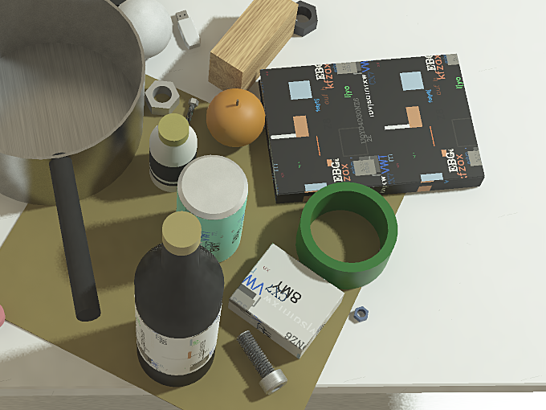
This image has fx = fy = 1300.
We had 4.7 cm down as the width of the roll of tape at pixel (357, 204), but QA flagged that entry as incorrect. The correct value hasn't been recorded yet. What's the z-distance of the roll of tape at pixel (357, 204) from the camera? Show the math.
Actual size ≈ 9.4 cm
Edges: (305, 205), (387, 260)
Size in the image = √((387 − 305)² + (260 − 205)²) = 99 px
Depth = focal length × actual size ÷ size in the image = 1300 × 9.4 ÷ 99 = 123.4 cm
